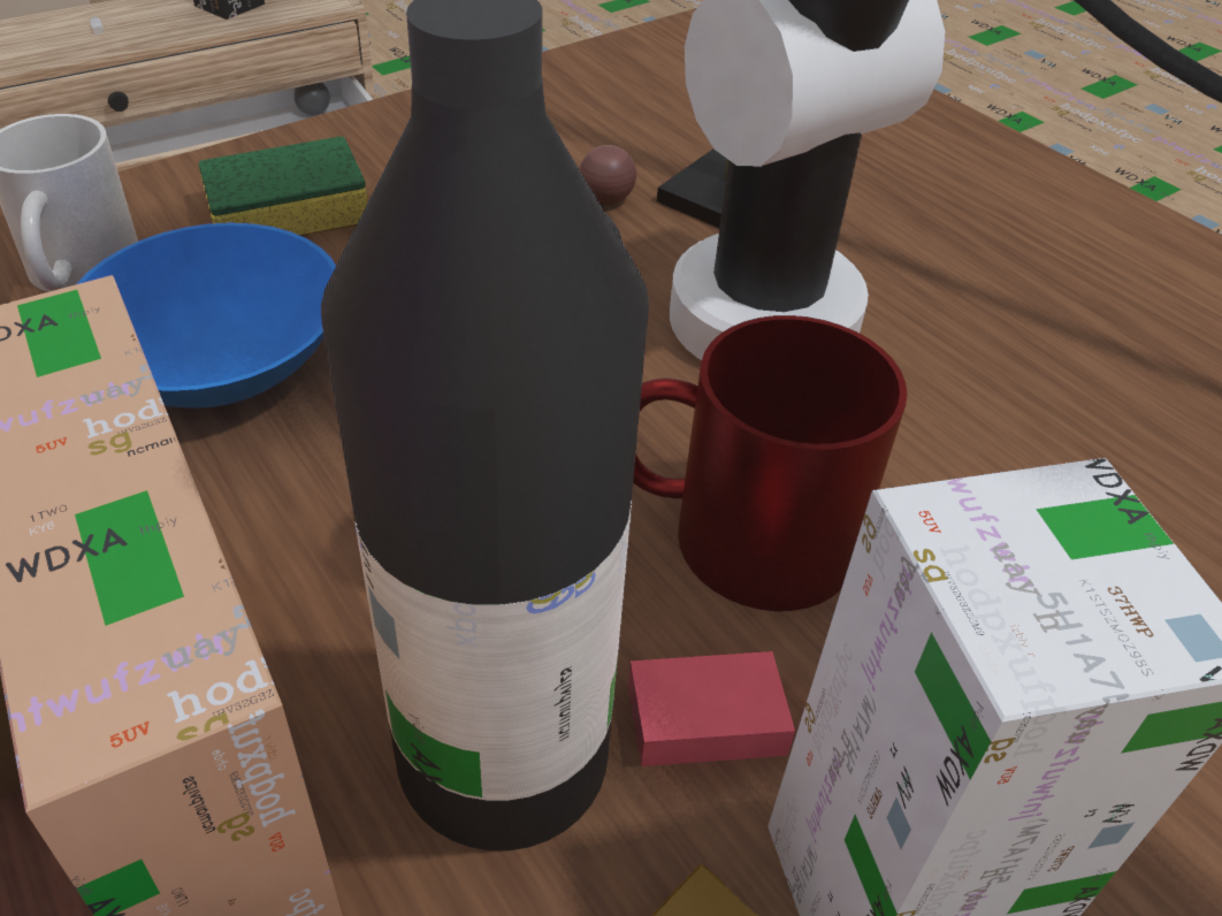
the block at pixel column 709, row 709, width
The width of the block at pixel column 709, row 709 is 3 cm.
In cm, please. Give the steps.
Real size = 3.0 cm (your figure)
There's nothing to calculate: the width is 3.0 cm.
